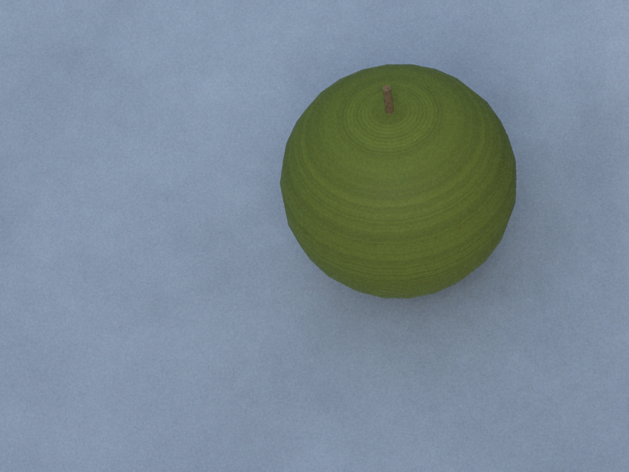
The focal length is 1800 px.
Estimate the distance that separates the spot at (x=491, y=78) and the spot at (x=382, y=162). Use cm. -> ~11.2 cm
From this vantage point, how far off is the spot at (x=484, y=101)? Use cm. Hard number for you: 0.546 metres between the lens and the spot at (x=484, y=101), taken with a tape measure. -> 54.6 cm
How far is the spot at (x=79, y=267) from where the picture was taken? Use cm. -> ~59 cm
